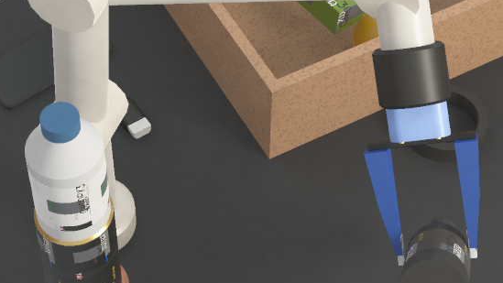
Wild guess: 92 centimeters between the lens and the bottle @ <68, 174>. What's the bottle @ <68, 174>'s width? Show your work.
Depth ≈ 102.1 cm
Edges: (29, 177), (105, 165)
Apparent size = √((105 − 29)² + (177 − 165)²) = 77 px
Focal length ≈ 1320 px
Real size = depth × apparent size / focal length = 102.1 × 77 / 1320 = 6.0 cm
